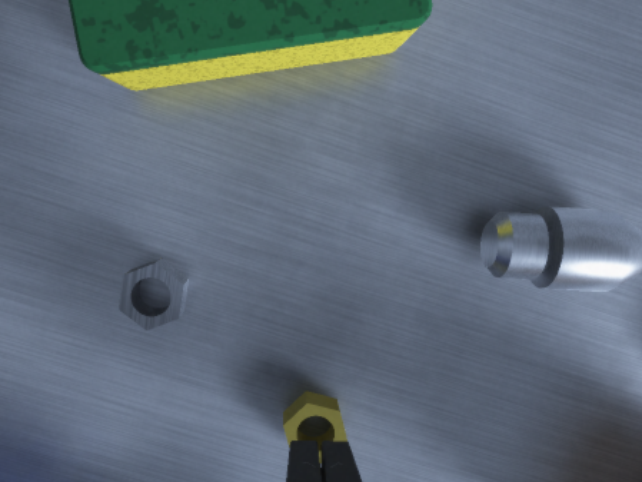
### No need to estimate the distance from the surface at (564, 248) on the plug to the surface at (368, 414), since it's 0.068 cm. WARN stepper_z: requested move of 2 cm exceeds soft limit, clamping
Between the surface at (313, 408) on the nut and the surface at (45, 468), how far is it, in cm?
8.1 cm

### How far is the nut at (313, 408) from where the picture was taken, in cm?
15.1 cm

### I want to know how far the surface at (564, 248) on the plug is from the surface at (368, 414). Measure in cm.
I think there's been a mix-up: it looks like 7.1 cm, not 0.068 cm.

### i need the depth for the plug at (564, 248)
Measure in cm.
13.6 cm

